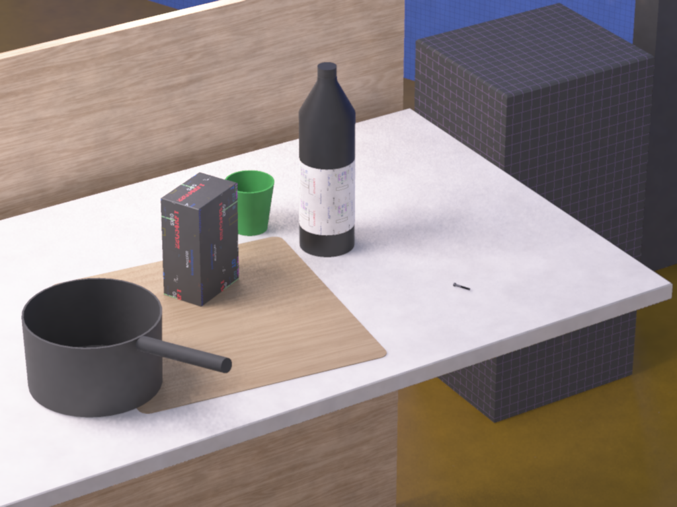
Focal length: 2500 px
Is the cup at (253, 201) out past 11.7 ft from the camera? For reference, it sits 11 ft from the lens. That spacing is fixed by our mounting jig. no
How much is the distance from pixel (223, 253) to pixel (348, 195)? 0.6 ft
